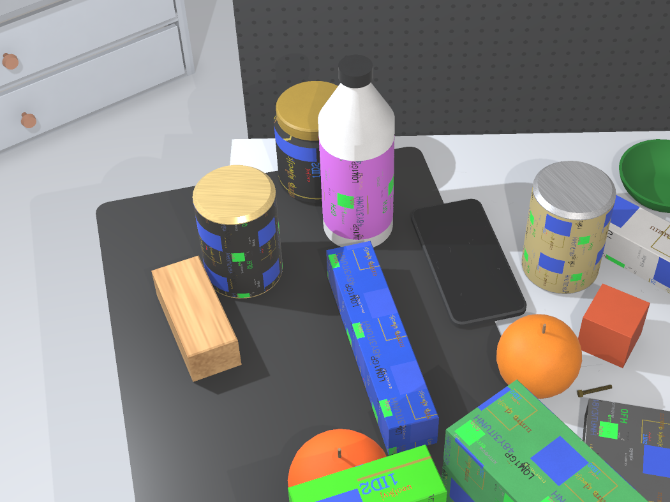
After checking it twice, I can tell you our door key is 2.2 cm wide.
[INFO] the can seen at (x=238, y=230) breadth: 7.1 cm
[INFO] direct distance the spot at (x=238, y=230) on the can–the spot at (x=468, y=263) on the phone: 23 cm
